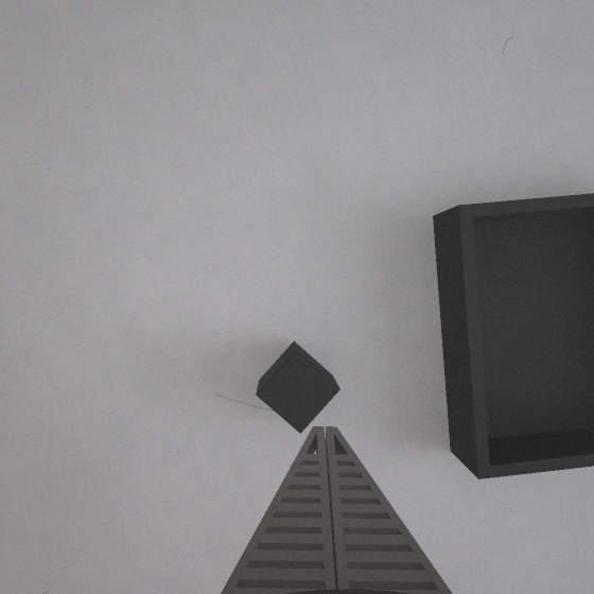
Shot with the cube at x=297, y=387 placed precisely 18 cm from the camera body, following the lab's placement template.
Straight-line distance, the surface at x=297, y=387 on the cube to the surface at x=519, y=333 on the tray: 12 cm.
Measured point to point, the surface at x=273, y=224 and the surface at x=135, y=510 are 17 cm apart.
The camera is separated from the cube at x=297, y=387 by 18 cm.
